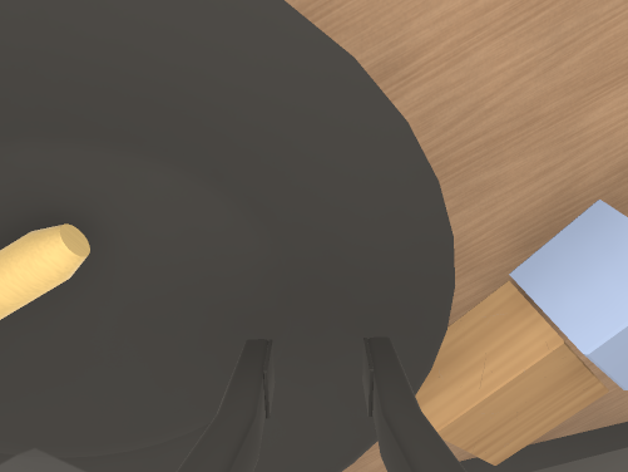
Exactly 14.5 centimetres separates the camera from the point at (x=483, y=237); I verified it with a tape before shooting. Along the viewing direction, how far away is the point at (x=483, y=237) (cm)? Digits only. 14.5
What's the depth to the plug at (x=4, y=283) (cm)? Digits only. 9.5
